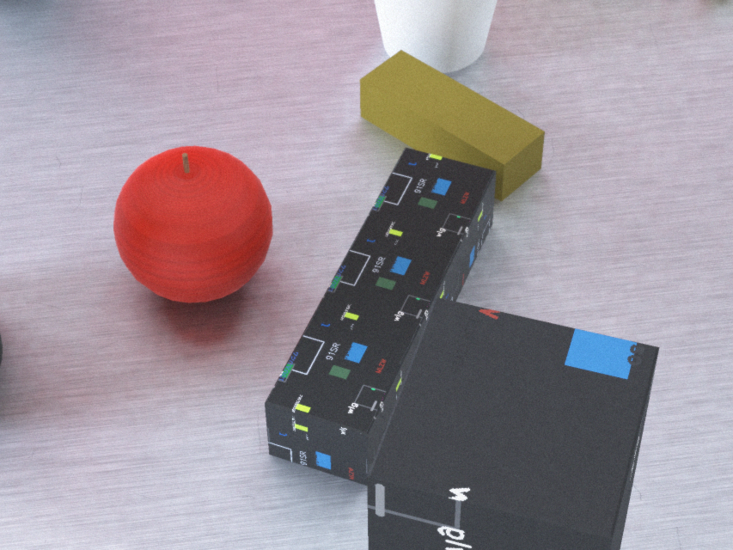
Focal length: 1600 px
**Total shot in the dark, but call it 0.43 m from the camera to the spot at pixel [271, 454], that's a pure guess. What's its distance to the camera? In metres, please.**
approximately 0.71 m

